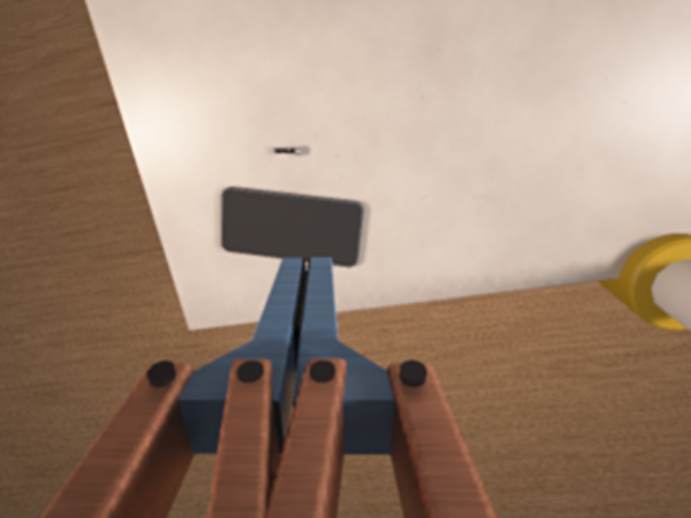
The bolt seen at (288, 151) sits 38 centimetres from the camera.
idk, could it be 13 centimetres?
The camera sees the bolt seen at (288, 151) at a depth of 38 centimetres.
